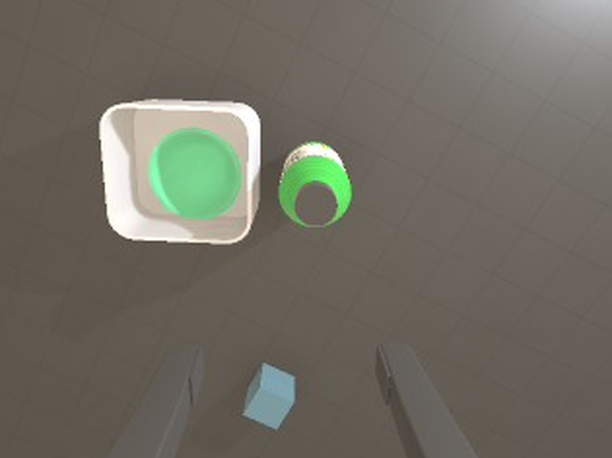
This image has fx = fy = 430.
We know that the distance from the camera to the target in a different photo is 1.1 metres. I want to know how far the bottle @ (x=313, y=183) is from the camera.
0.298 metres
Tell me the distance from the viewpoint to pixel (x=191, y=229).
0.378 metres
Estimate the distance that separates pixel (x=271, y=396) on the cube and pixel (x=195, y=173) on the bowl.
0.236 metres
